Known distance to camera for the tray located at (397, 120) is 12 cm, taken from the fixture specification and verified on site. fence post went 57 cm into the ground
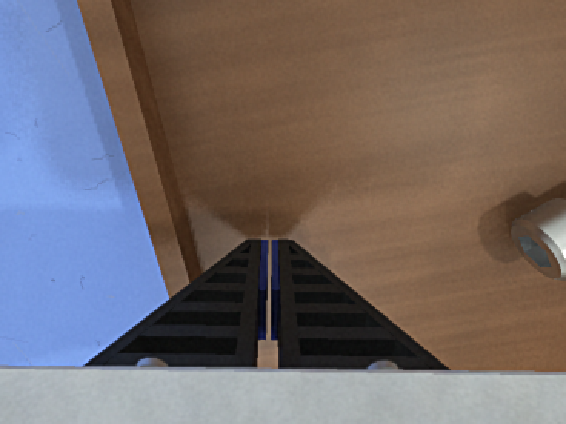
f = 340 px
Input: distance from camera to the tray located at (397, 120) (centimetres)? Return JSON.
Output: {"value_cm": 12}
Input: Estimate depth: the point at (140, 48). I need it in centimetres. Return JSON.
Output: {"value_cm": 10.6}
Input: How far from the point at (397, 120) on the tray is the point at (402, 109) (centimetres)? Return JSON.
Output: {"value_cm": 0.4}
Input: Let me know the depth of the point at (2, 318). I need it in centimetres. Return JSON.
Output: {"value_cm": 13.6}
